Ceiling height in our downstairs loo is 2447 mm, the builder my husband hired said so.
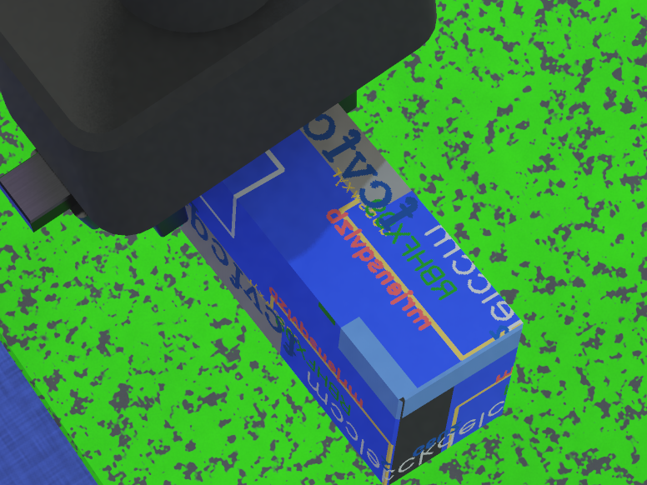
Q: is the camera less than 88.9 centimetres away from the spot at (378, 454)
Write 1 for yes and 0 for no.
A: 1
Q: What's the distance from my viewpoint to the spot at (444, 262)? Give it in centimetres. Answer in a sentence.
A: Relative to the camera, the spot at (444, 262) sits at a depth of 73.3 centimetres.
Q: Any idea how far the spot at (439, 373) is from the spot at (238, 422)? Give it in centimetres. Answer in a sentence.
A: Measured in 3D, the distance from the spot at (439, 373) to the spot at (238, 422) is 38.7 centimetres.
